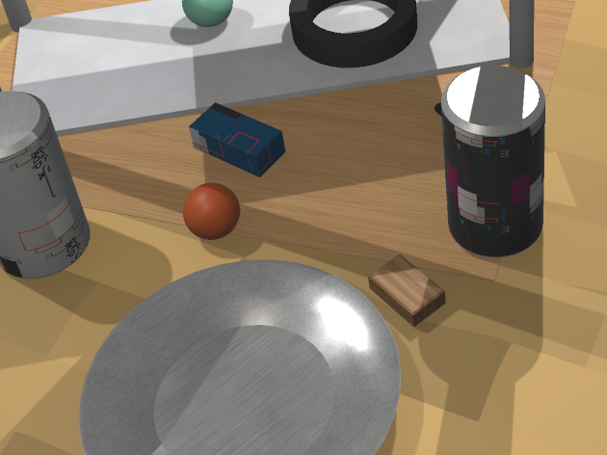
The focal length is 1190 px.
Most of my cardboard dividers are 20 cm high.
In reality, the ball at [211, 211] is 3.8 cm wide.
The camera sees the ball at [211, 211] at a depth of 81.3 cm.
